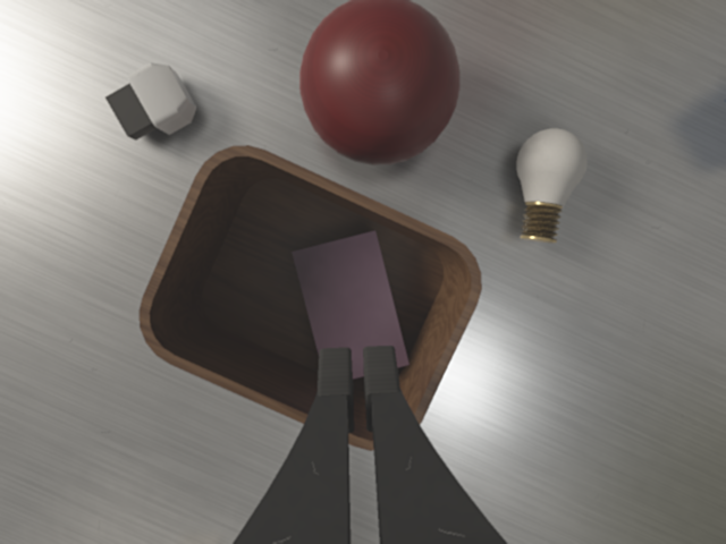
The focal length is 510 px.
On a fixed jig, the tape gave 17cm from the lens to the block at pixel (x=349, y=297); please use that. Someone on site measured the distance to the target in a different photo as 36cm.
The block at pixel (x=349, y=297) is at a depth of 17cm.
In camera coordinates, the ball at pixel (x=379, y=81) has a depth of 14cm.
